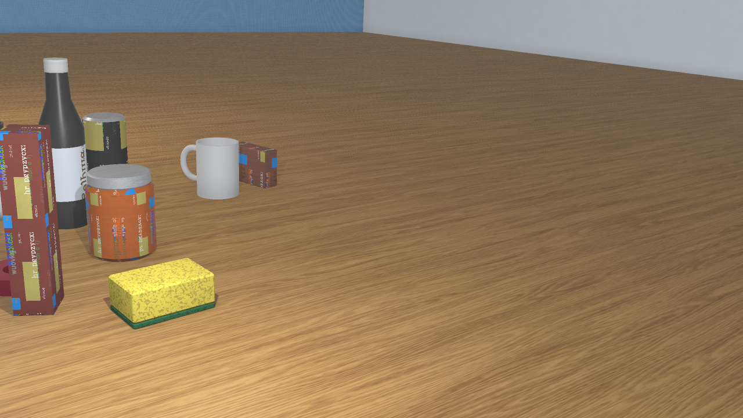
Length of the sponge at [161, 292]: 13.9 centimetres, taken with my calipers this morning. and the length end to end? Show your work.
Real size: about 13.9 cm (as stated)
So the length is 13.9 cm.
